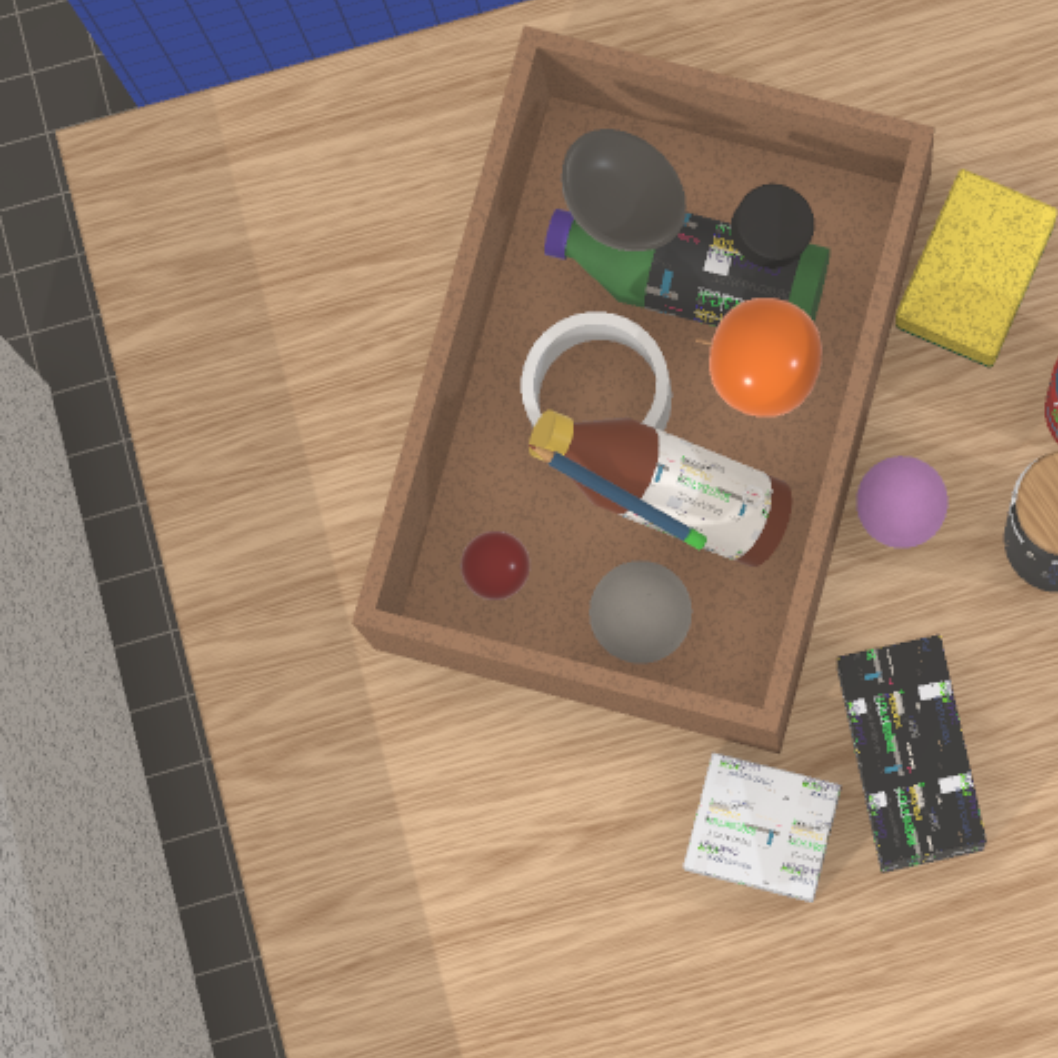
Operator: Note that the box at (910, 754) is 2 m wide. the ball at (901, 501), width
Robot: 0.05 m
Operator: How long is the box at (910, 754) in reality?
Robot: 0.13 m
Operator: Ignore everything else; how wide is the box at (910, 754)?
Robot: That 2 m doesn't fit this picture. I'd estimate 0.06 m.
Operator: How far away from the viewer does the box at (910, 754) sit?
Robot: 2.46 m
